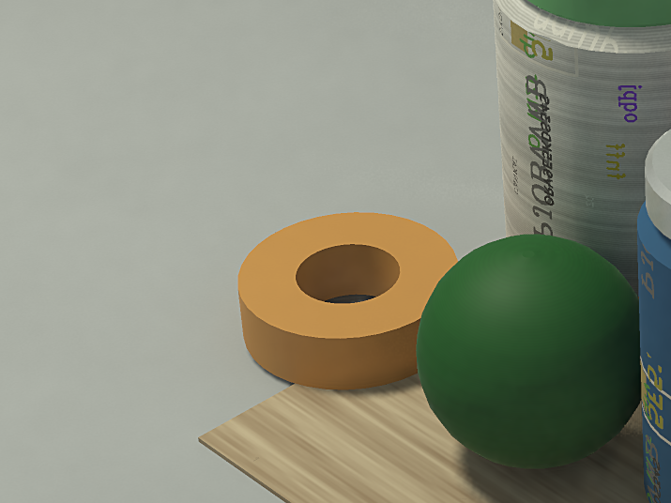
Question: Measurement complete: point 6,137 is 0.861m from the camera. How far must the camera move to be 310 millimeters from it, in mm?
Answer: 551

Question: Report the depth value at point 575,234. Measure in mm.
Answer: 727

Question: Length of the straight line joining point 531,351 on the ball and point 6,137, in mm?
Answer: 225

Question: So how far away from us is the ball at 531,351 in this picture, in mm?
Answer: 687

